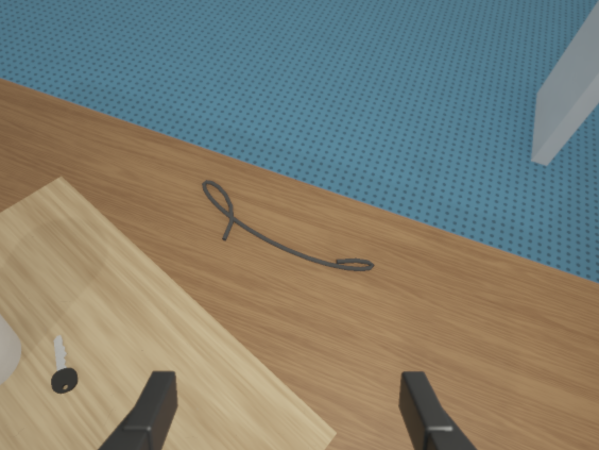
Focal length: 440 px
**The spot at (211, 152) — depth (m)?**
0.484 m

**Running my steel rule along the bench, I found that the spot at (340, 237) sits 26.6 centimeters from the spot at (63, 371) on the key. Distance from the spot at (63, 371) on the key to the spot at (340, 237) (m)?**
0.266 m

